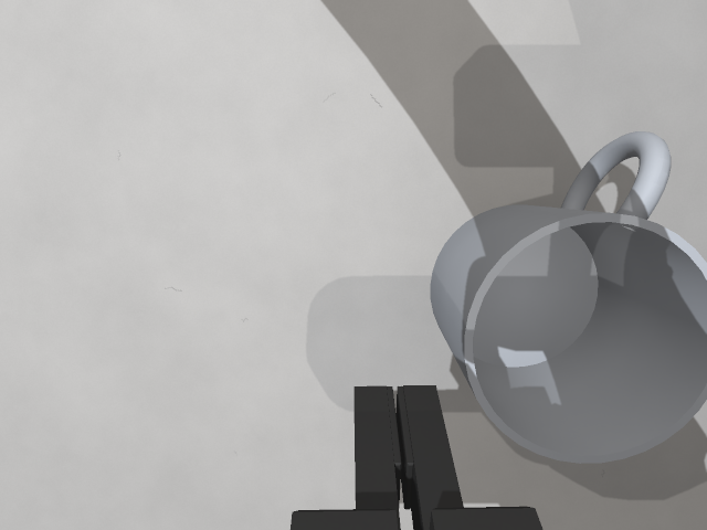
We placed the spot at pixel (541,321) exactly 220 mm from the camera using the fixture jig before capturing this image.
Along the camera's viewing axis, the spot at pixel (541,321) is 220 mm out.
